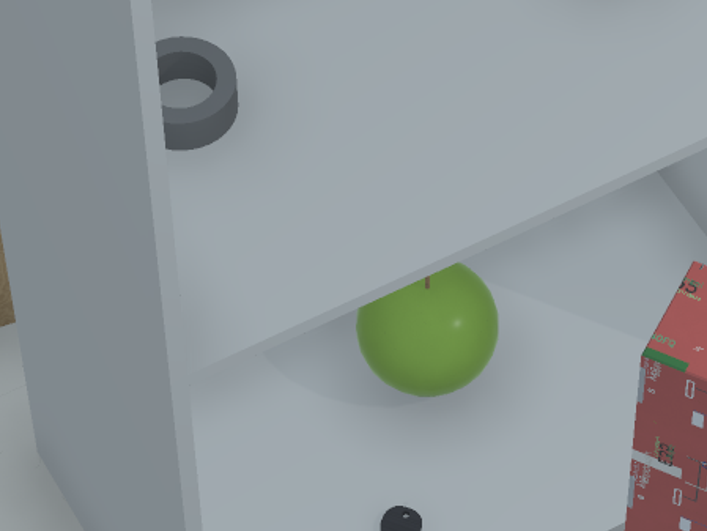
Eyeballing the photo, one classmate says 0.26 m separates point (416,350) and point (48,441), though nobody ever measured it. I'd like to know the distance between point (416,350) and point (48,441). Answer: Around 0.19 m.
